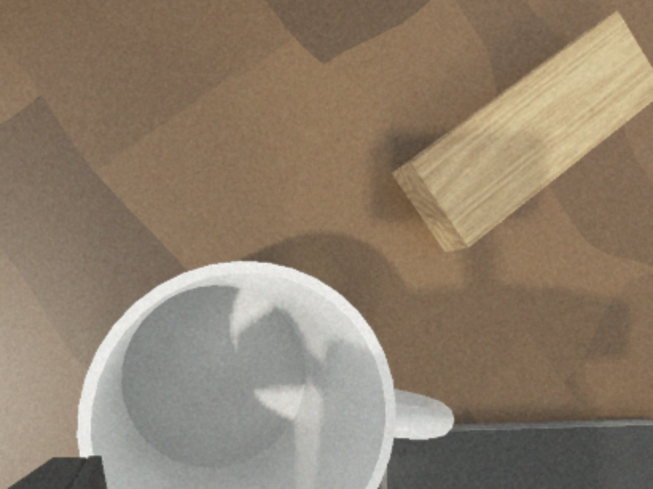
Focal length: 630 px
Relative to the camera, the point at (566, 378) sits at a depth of 31.1 cm.
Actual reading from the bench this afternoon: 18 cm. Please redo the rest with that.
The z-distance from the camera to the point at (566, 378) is 18 cm.
